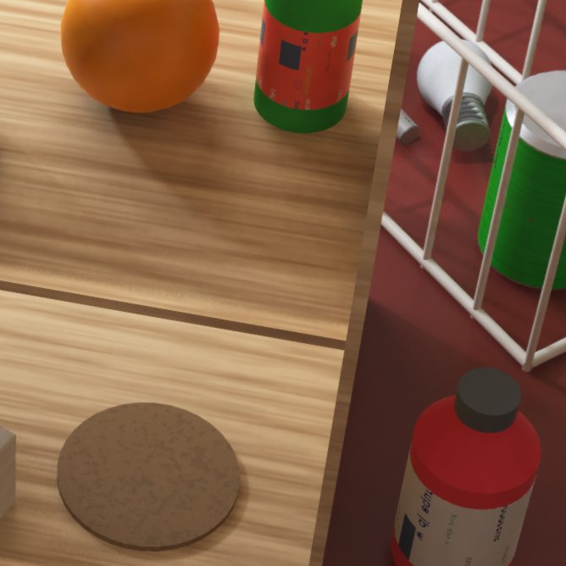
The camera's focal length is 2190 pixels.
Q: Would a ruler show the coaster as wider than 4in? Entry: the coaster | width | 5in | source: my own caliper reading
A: Yes.
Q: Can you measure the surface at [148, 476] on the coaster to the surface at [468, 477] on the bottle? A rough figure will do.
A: 9in.
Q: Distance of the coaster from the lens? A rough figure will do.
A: 60in.
